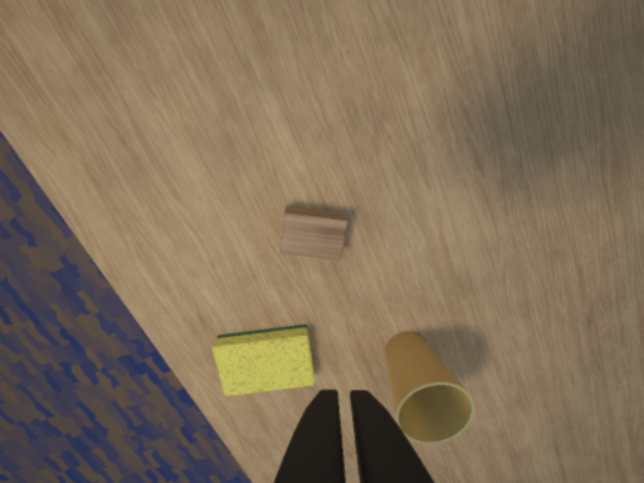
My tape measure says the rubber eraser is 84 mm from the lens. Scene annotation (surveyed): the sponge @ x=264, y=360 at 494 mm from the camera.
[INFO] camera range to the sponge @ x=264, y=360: 494 mm
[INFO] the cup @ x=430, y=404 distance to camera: 480 mm
